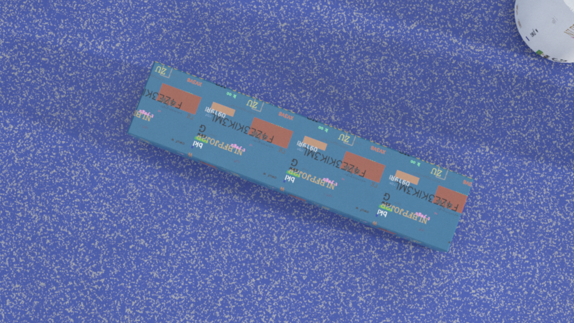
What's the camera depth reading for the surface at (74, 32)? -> The camera is separated from the surface at (74, 32) by 619 mm.
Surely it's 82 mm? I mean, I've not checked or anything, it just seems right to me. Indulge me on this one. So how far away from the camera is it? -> The depth of the surface at (74, 32) is 619 mm.
